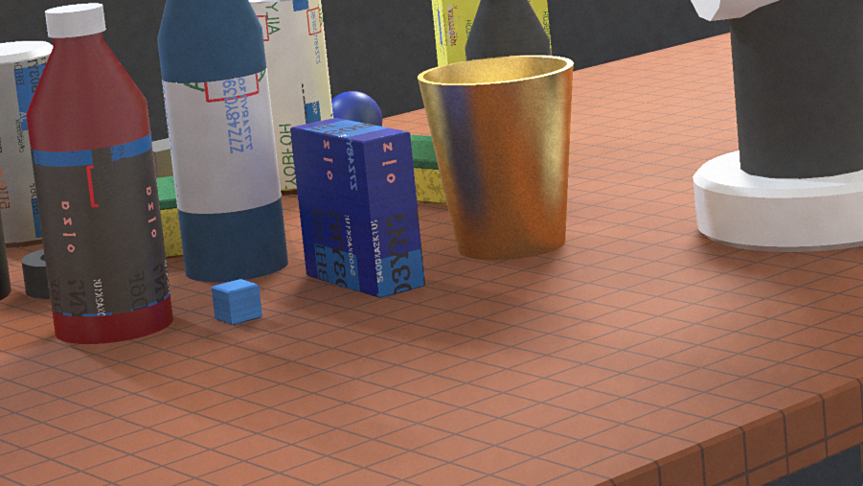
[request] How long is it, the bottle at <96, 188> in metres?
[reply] Approx. 0.176 m
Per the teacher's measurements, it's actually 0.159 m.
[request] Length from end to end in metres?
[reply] 0.159 m
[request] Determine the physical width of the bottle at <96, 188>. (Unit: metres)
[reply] Approx. 0.056 m
